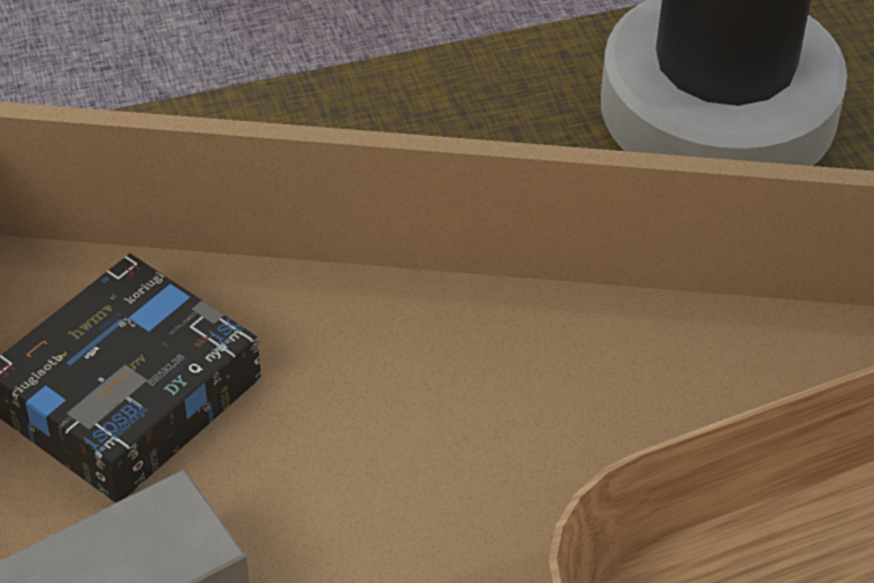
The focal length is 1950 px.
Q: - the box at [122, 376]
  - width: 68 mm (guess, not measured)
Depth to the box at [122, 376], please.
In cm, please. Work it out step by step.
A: Real size ≈ 8.6 cm
Edges: (39, 447), (203, 301)
Apparent size = sqrt((203 - 39)^2 + (447 - 301)^2) = 220 px
Depth = focal length * real size / apparent size = 1950 * 8.6 / 220 = 76.2 cm
